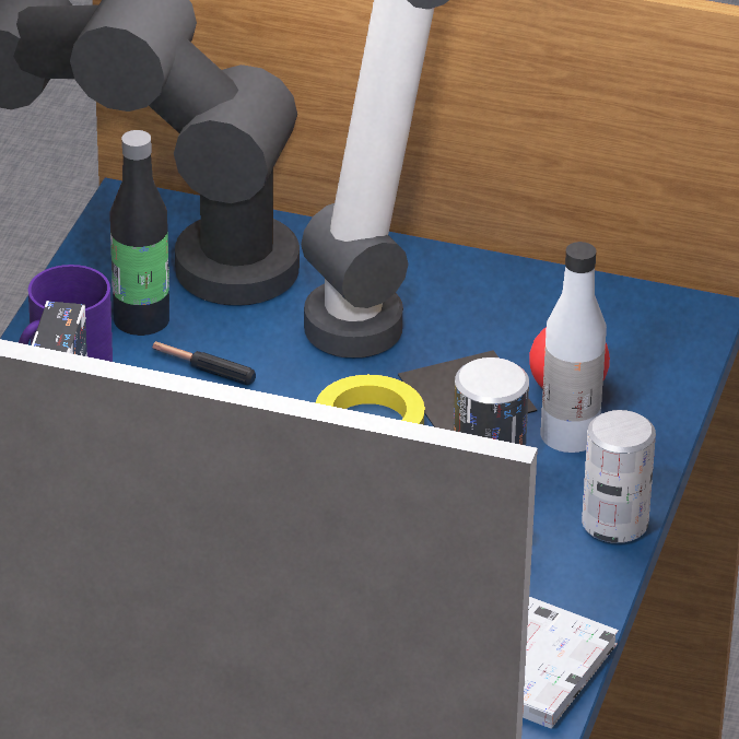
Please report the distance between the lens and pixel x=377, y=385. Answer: Depth: 3.79 m.
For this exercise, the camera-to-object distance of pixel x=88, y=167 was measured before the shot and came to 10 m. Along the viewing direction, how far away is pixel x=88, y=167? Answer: That's 10 m.
